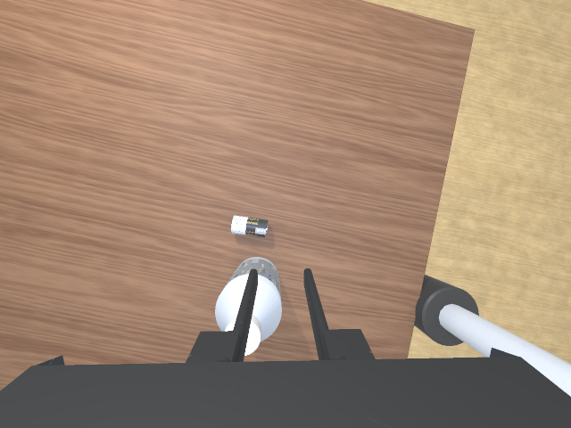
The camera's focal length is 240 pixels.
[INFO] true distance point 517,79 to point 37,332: 178 centimetres.
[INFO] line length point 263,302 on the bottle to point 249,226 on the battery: 13 centimetres.
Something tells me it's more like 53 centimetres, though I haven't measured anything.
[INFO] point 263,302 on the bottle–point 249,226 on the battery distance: 13 centimetres.
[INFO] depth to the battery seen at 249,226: 34 centimetres.
